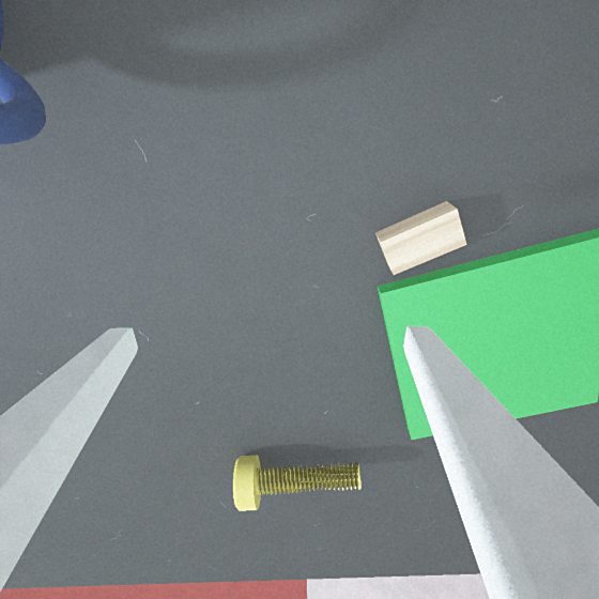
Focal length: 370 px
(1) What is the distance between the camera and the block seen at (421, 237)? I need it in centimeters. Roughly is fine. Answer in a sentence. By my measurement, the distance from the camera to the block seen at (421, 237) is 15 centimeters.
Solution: Along the camera's viewing axis, the block seen at (421, 237) is 15 centimeters out.
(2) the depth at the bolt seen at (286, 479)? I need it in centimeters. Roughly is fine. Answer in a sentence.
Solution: The camera depth at the bolt seen at (286, 479) is 22 centimeters.
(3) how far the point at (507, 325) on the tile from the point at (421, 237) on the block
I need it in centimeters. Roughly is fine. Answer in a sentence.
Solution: The segment joining the point at (507, 325) on the tile and the point at (421, 237) on the block has a length of 7 centimeters.
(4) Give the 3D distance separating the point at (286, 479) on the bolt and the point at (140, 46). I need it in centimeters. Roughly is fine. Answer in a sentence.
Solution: Measured point to point, the point at (286, 479) on the bolt and the point at (140, 46) are 22 centimeters apart.
